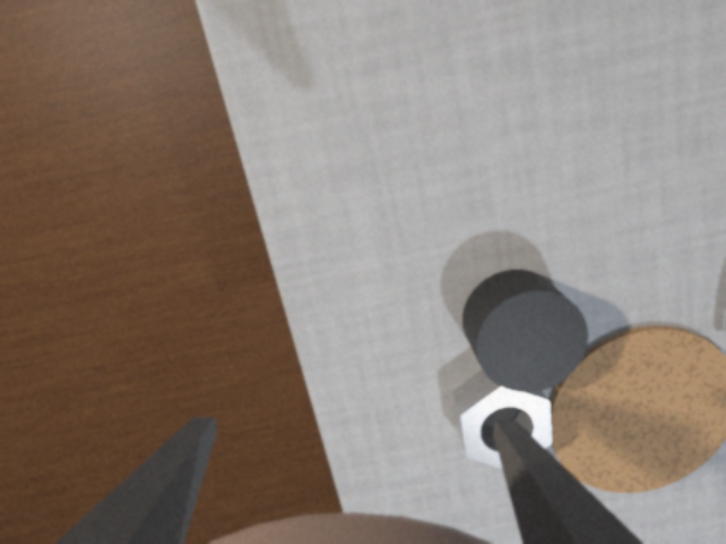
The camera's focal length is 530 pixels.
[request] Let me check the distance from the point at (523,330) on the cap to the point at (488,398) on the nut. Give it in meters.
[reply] 0.037
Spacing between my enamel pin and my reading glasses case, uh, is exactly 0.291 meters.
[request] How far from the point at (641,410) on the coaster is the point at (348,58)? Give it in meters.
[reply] 0.208
